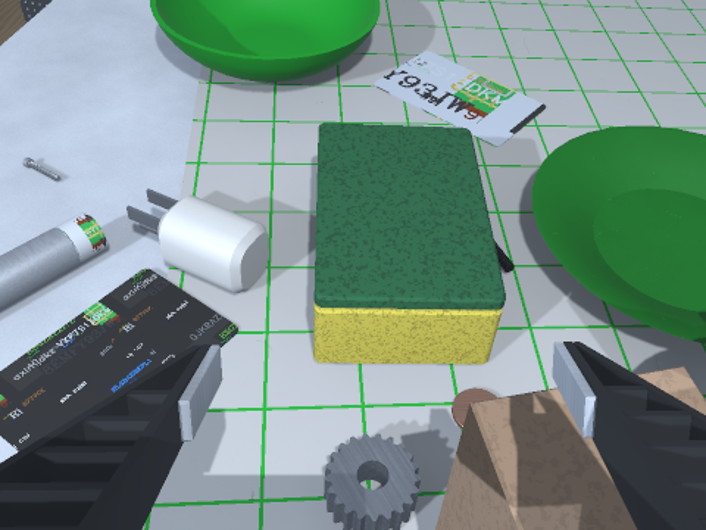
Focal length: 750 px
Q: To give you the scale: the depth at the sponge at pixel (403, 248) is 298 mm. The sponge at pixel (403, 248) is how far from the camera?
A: 298 mm
